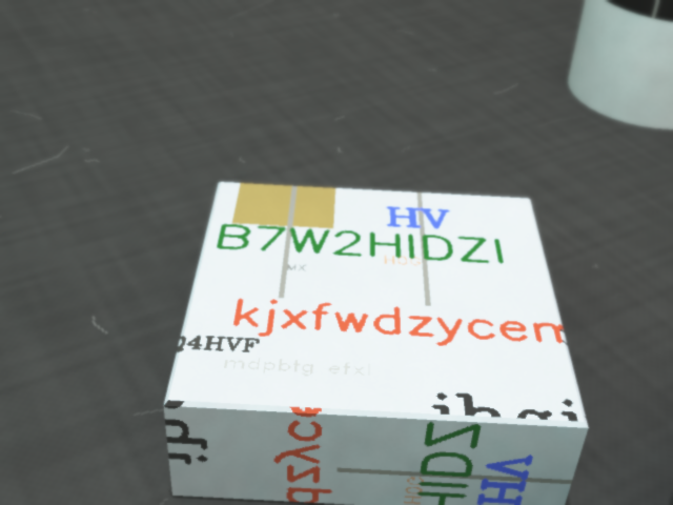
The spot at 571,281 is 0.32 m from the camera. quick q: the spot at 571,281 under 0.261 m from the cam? No
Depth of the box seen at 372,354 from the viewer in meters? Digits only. 0.234
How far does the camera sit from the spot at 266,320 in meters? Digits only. 0.243
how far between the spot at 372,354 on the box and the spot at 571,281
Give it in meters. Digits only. 0.114
